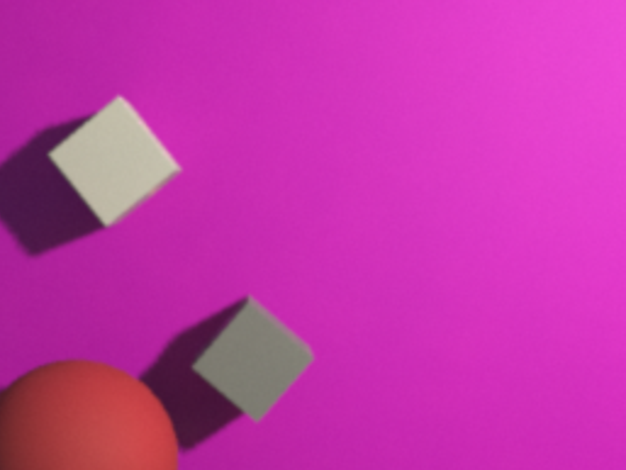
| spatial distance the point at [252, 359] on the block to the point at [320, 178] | 6.9 centimeters |
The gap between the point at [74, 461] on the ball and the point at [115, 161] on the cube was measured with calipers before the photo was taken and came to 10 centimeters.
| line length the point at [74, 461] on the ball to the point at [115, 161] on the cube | 10 centimeters |
